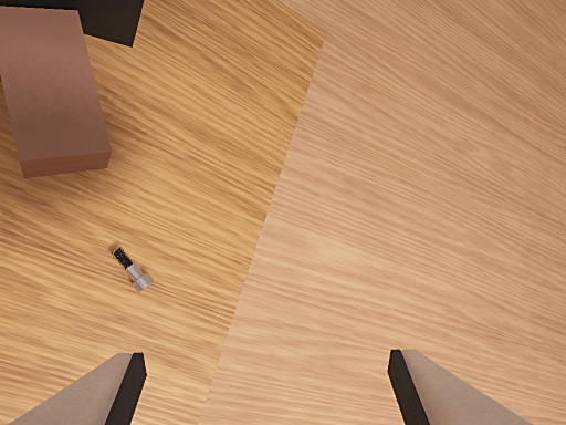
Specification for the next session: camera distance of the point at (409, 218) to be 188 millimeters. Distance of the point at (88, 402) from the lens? around 72 millimeters
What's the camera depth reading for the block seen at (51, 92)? around 245 millimeters
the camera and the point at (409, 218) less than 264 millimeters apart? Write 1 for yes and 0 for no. 0
